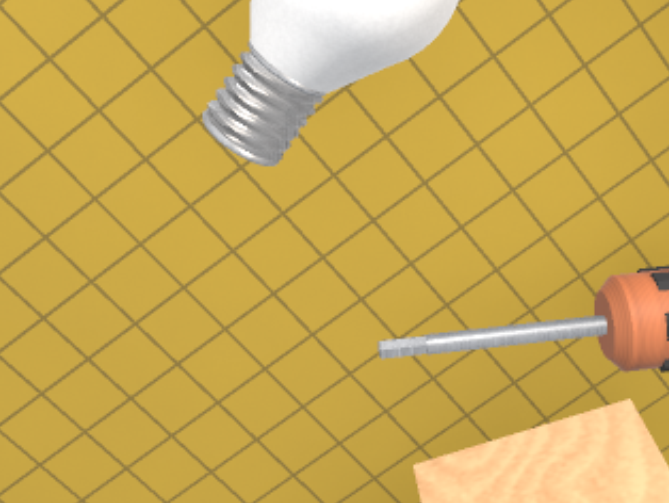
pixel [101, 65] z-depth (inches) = 8
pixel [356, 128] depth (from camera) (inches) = 8
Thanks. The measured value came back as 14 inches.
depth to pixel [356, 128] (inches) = 14
